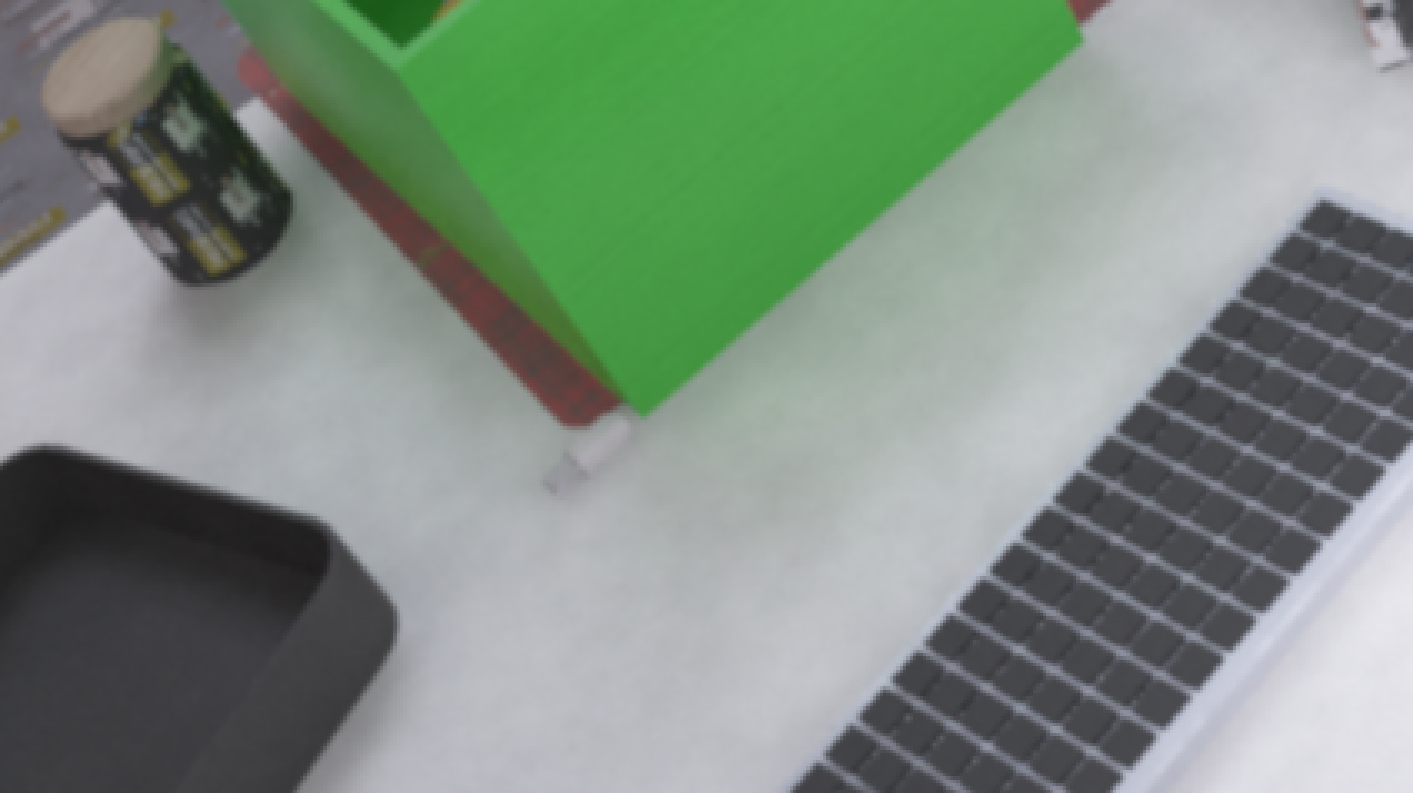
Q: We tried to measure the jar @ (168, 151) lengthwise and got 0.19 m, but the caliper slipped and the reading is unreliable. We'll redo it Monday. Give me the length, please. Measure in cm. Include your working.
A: Depth ≈ 160.8 cm
Endpoints: (77, 40), (258, 263)
Apparent size = √((258 - 77)² + (263 - 40)²) = 287 px
Focal length ≈ 3330 px
True size = depth · apparent size / focal length = 160.8 · 287 / 3330 = 13.9 cm
